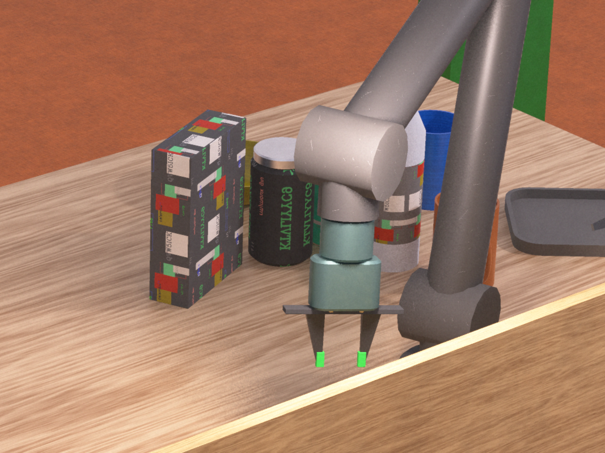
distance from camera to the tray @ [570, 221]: 3.96 m
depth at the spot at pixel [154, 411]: 3.43 m
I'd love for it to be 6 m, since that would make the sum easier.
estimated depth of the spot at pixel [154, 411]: 3.43 m
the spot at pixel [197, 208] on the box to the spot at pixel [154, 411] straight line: 0.32 m
